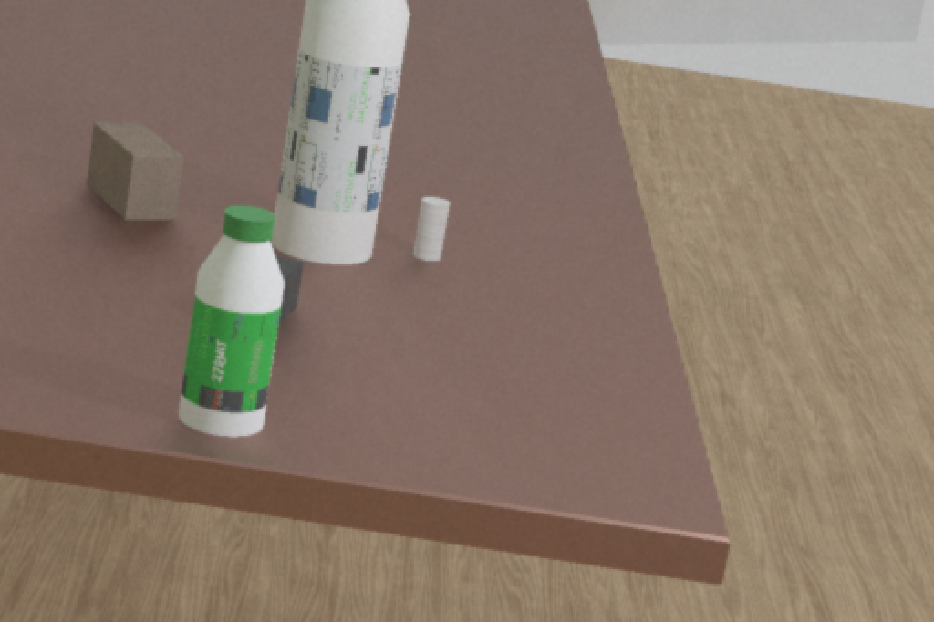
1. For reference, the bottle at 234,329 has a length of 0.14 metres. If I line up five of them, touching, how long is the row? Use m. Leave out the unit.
0.7
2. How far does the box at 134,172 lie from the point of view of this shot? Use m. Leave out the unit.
1.9
